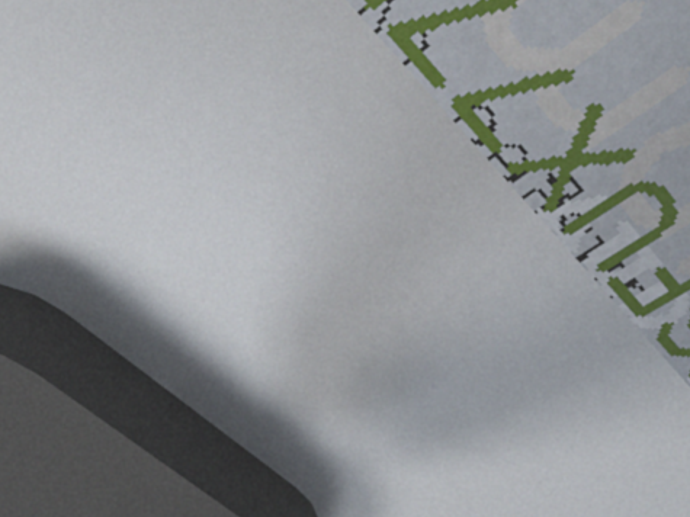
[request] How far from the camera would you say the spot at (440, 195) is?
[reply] 9.2 cm
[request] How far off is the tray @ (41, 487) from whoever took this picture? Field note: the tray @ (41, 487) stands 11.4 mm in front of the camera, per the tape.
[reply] It looks closer to 11.4 cm, so I'd double-check that 11.4 mm.
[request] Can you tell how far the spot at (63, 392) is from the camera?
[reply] 9.4 cm
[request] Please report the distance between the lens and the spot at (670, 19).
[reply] 6.1 cm
